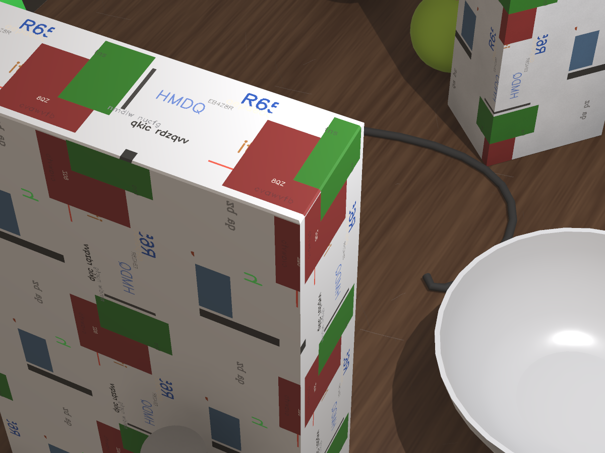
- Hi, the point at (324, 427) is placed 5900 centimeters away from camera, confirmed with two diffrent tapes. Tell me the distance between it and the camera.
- Roughly 65.5 centimeters. The 5900 centimeters figure must have the wrong number or unit.
